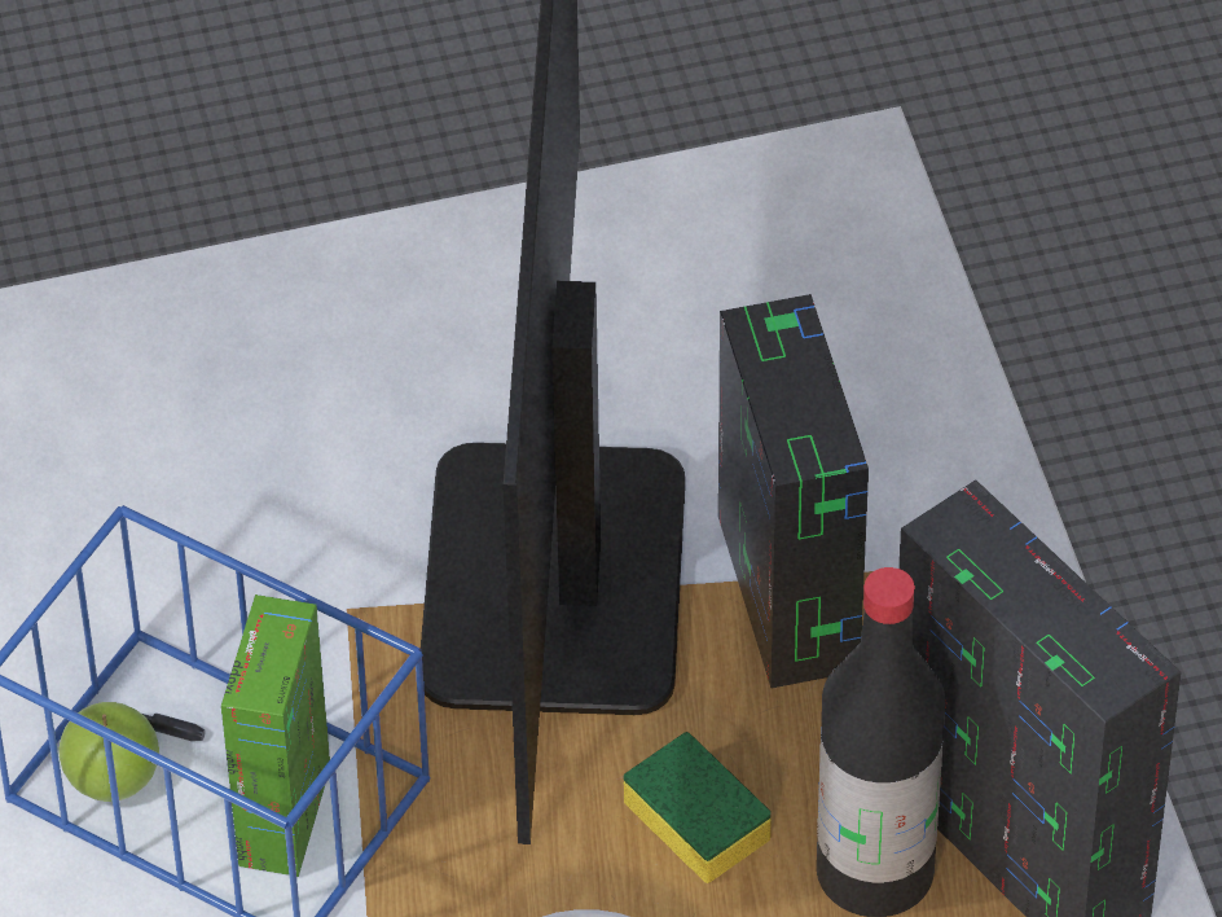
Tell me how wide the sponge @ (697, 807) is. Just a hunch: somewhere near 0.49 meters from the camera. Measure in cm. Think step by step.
Distance: about 356.1 cm
Opposite edges: (663, 840), (730, 773)
Size in pixels = sqrt((730 - 663)^2 + (840 - 773)^2) = 95 px
Focal length: about 5520 px
True size = distance * size in pixels / focal length = 356.1 * 95 / 5520 = 6.1 cm
